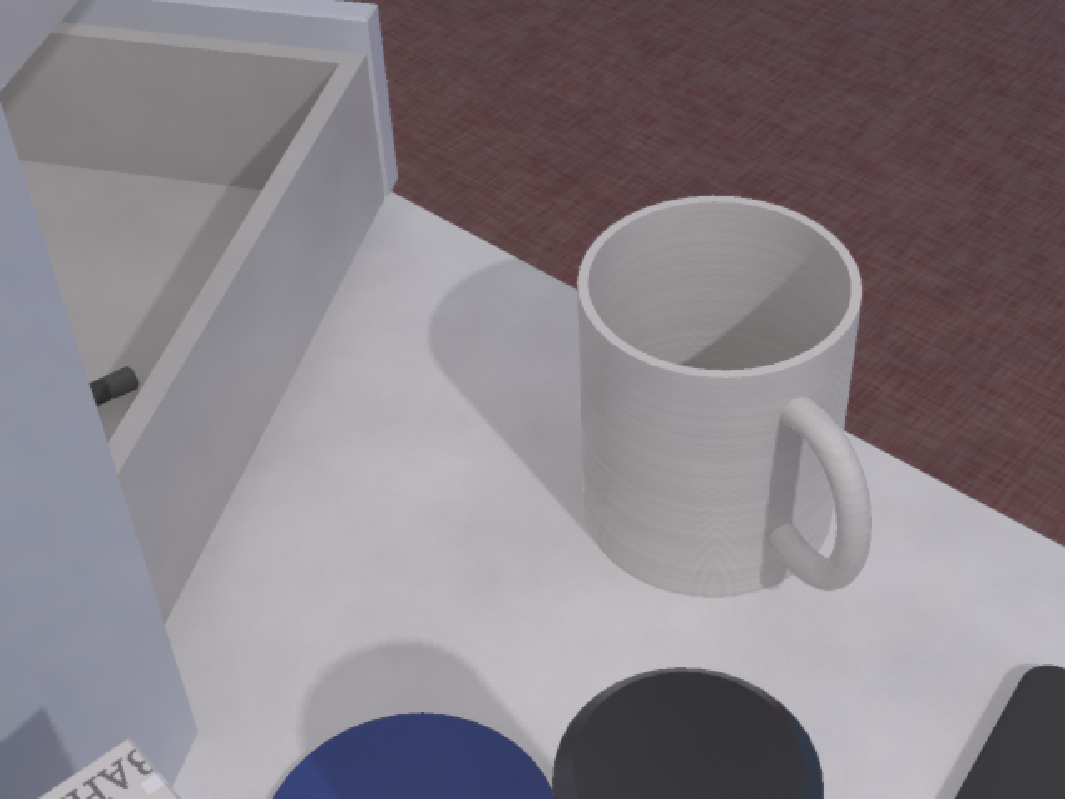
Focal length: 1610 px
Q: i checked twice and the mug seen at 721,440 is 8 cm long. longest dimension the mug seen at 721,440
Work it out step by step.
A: Actual span ≈ 8.0 cm (from the question)
So the length is 8.0 cm.
